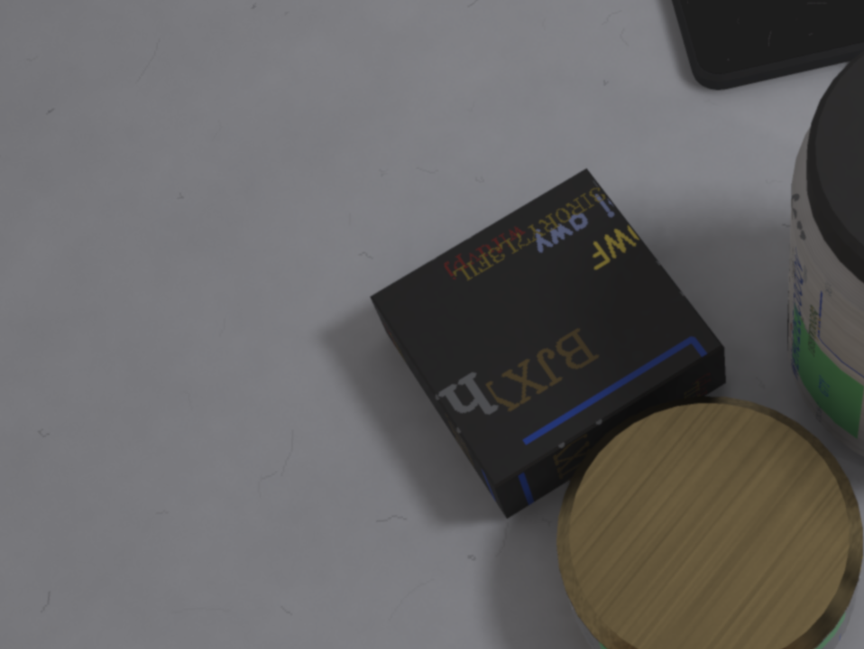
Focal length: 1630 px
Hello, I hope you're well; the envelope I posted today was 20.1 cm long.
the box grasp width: 8.2 cm
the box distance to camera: 49.4 cm
